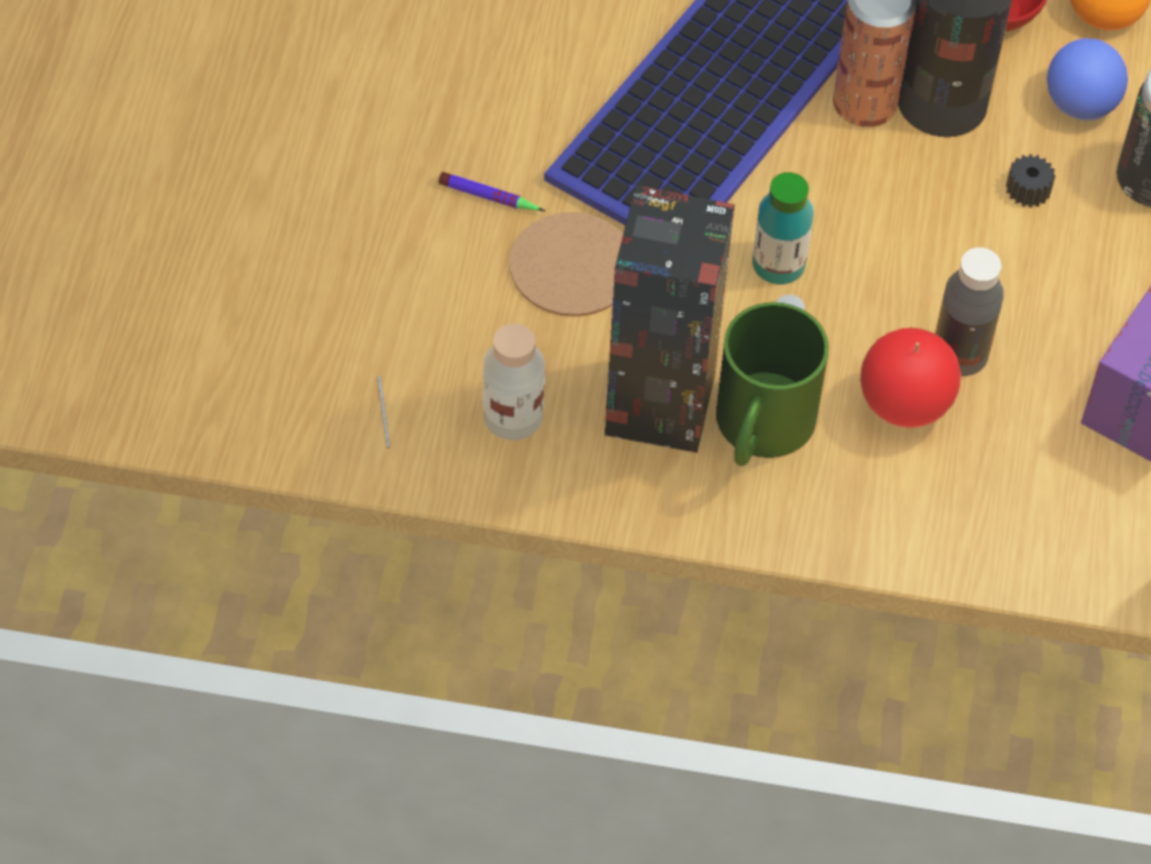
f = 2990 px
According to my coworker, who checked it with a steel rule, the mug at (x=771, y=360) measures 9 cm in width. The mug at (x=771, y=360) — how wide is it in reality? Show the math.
Actual size = 9.0 cm (as stated)
There's nothing to calculate: the width is 9.0 cm.
